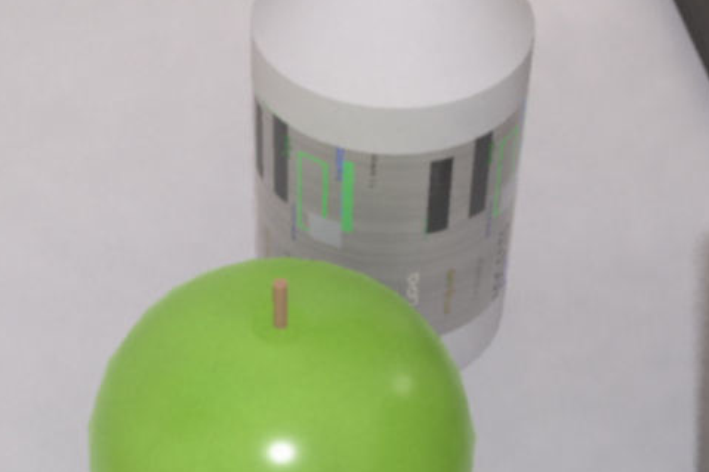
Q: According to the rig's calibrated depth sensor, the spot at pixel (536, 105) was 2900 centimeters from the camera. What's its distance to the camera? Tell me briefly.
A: 2900 centimeters can't be right. It looks like about 45.2 centimeters.
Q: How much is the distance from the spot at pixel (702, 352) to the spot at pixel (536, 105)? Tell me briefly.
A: Estimated: 9.2 centimeters.
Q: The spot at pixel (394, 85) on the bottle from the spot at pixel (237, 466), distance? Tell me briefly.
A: Around 8 centimeters.
